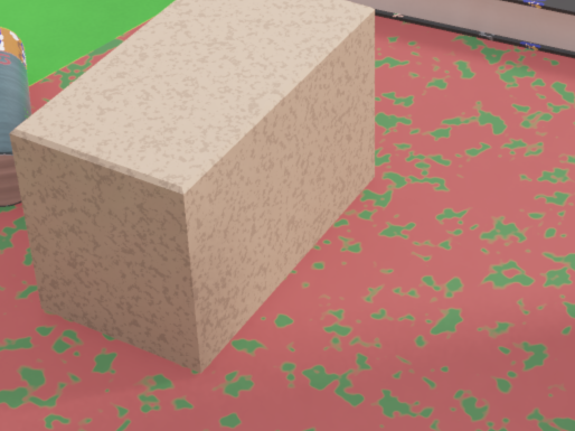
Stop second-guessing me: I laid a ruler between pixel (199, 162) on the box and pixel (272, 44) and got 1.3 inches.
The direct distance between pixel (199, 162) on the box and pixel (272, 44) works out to 1.3 inches.
